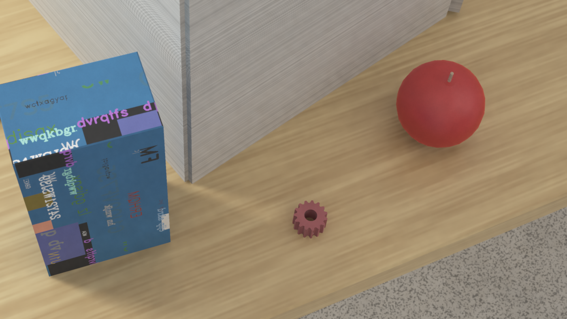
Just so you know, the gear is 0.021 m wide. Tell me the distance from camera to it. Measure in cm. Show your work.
Physical size = 2.1 cm (given)
Opposite edges: (293, 215), (326, 223)
Size in pixels = sqrt((326 - 293)^2 + (223 - 215)^2) = 34 px
Focal length ≈ 1000 px
Depth = focal length * physical size / size in pixels = 1000 * 2.1 / 34 = 61.8 cm
